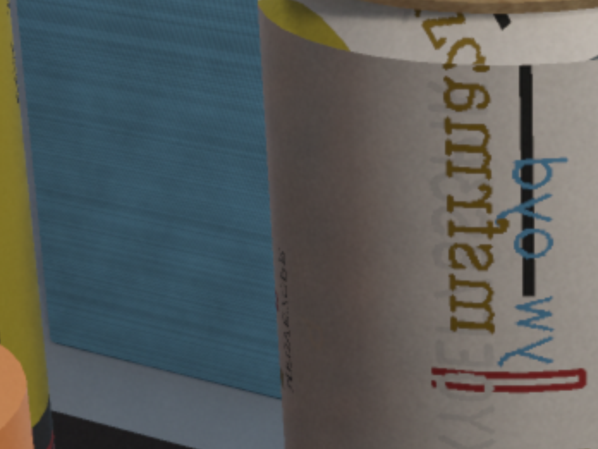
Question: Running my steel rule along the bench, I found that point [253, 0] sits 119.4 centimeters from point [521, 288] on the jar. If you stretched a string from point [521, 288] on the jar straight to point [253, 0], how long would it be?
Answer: 119.4 centimeters.

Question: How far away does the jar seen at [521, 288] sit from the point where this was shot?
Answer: 22.1 centimeters.

